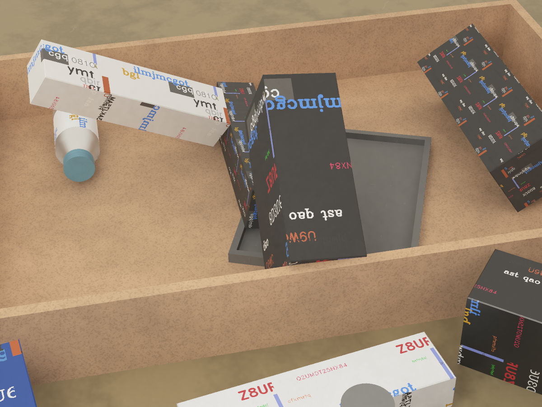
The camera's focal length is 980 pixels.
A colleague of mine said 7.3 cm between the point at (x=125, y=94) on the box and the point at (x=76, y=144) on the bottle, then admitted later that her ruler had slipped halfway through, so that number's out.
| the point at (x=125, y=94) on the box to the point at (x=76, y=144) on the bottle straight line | 9.3 cm. |
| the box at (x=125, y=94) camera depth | 89.2 cm. |
